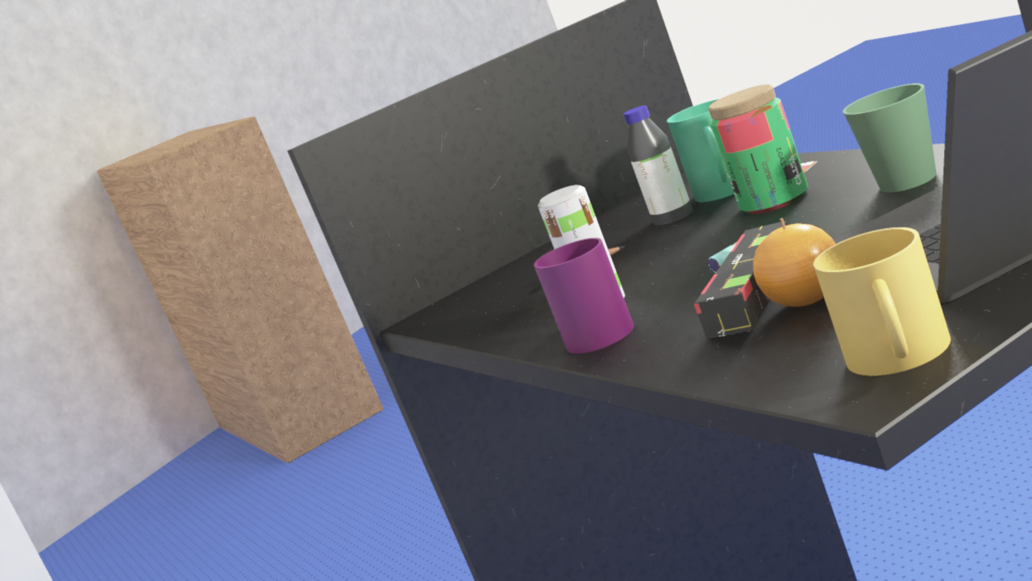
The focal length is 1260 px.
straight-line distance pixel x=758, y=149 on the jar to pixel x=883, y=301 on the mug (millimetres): 580
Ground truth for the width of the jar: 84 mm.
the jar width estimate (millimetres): 84
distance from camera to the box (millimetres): 1171
